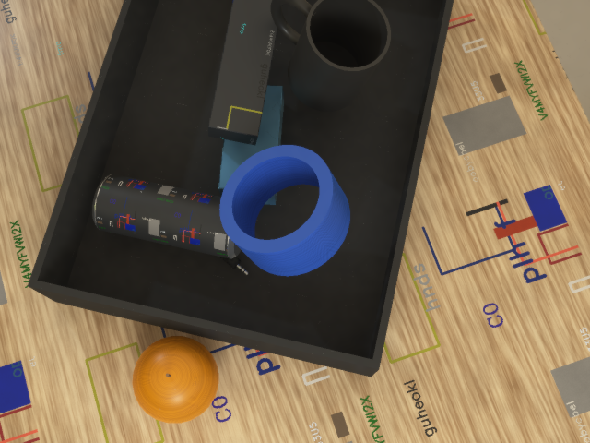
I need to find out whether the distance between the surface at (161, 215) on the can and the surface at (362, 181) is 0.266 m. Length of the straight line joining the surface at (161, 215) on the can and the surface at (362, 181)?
0.198 m

